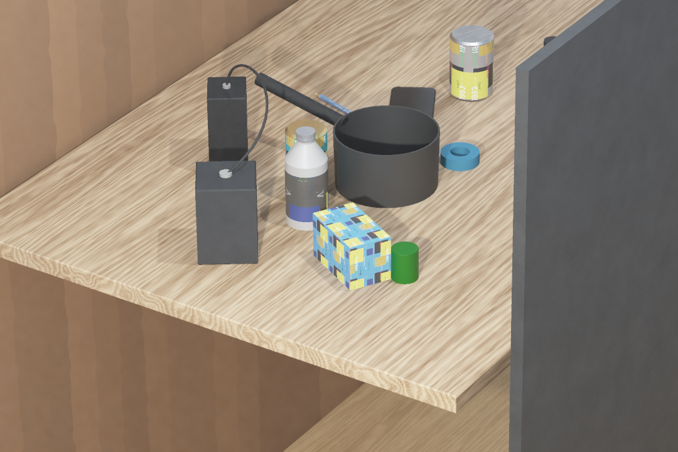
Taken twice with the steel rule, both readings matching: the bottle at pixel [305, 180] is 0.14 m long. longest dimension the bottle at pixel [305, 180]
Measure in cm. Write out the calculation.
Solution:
Real size ≈ 14.0 cm, as given
So the length is 14.0 cm.
